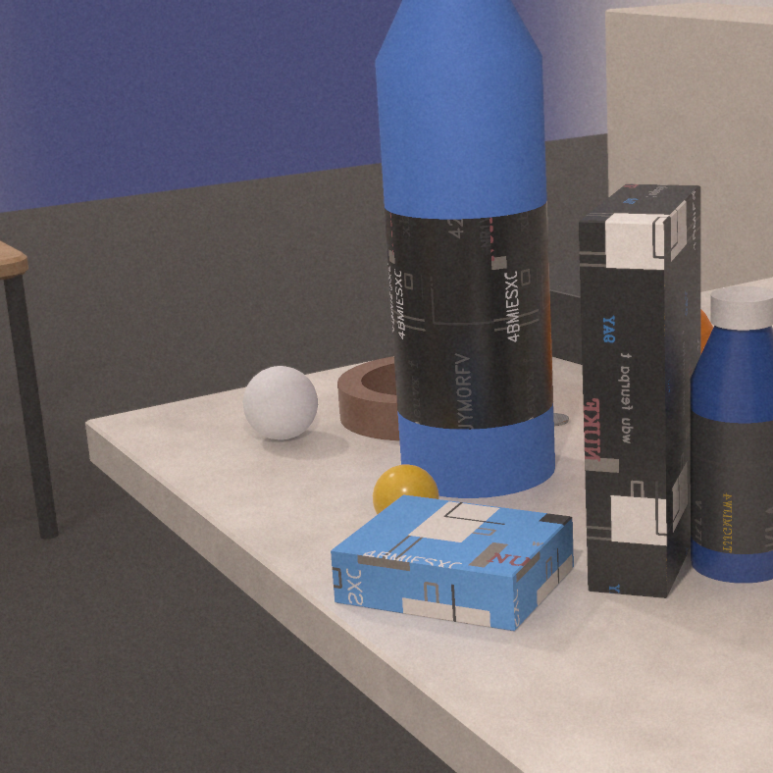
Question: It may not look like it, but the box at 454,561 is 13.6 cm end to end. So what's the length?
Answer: 13.6 cm

